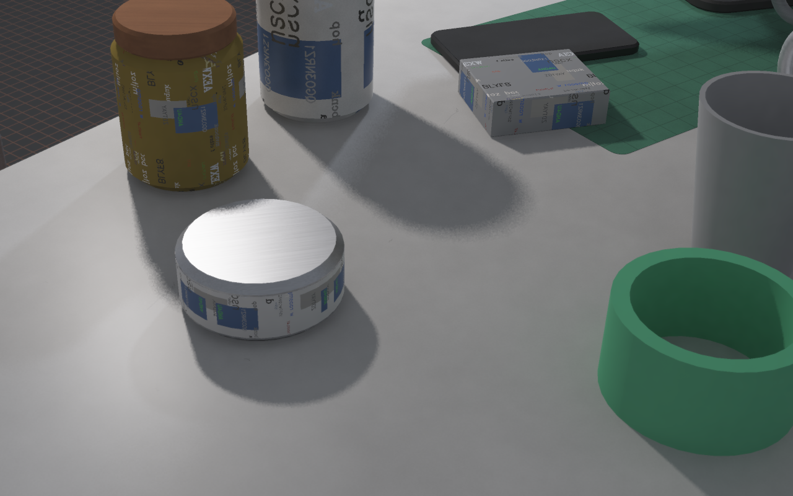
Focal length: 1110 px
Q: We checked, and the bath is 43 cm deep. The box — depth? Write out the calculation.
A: True size: about 9.5 cm
Edges: (463, 99), (605, 85)
Size in the image = sqrt((605 - 463)^2 + (99 - 85)^2) = 143 px
Distance = focal length * true size / size in the image = 1110 * 9.5 / 143 = 73.7 cm
